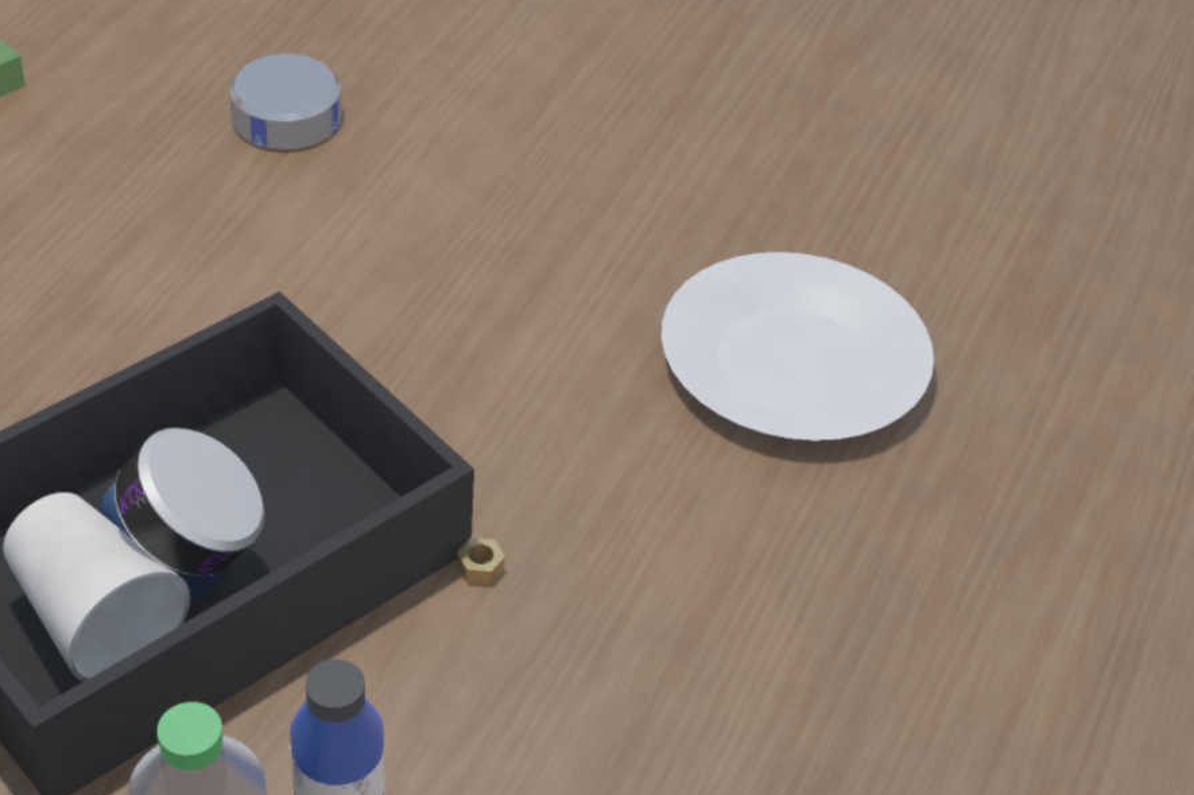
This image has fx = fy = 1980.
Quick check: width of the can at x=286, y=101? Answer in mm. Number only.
83
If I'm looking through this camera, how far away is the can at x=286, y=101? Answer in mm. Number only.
1503
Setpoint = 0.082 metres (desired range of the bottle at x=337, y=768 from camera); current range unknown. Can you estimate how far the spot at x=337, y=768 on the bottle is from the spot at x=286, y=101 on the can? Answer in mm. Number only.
646
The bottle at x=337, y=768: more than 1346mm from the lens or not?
Nope
